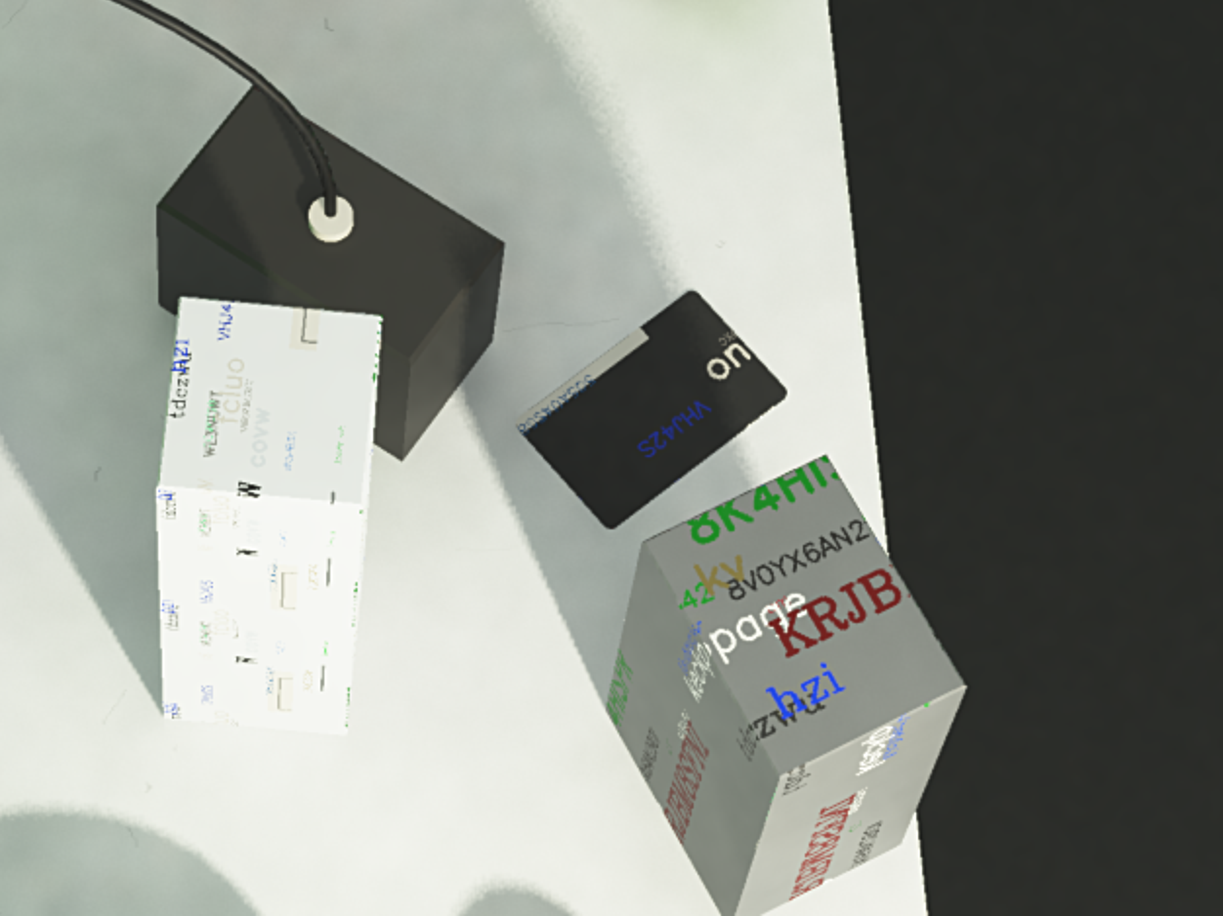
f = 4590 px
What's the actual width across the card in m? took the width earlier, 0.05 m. 0.05 m
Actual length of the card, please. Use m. Around 0.08 m
